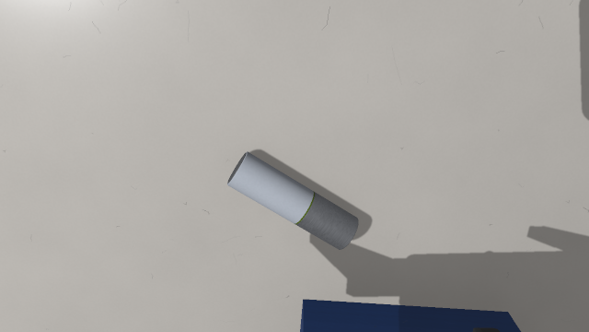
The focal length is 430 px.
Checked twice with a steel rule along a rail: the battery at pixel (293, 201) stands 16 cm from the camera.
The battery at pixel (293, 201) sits 16 cm from the camera.
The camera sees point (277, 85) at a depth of 16 cm.
